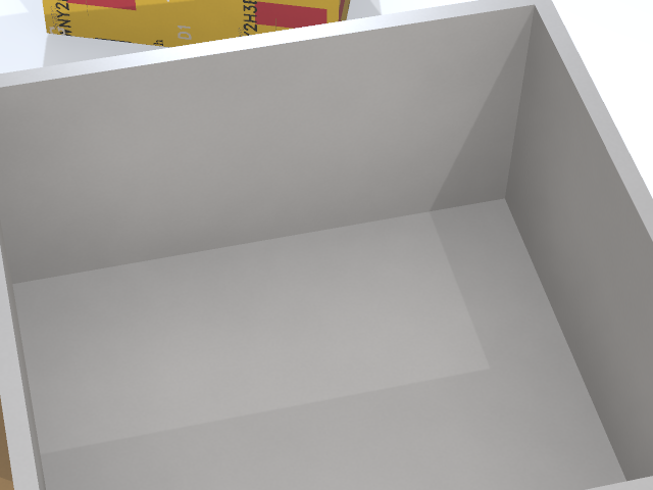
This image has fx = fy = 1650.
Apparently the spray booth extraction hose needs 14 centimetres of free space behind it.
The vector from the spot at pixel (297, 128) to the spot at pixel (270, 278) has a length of 4.4 centimetres.
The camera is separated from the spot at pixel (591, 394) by 41.1 centimetres.
